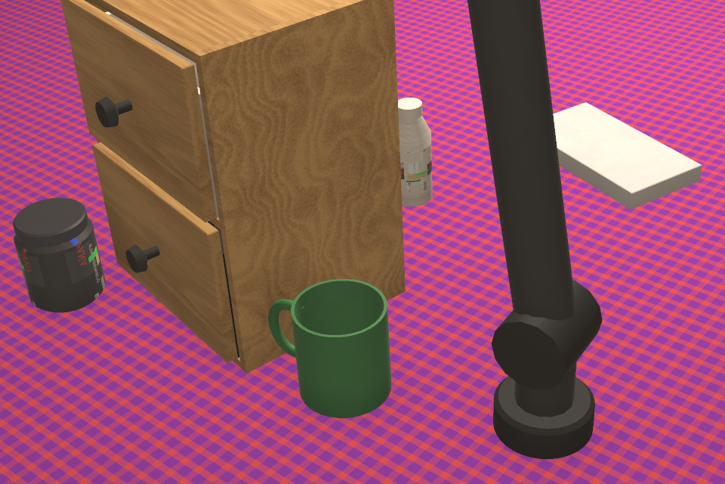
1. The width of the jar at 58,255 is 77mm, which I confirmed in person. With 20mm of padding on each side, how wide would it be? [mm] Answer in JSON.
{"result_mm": 117}
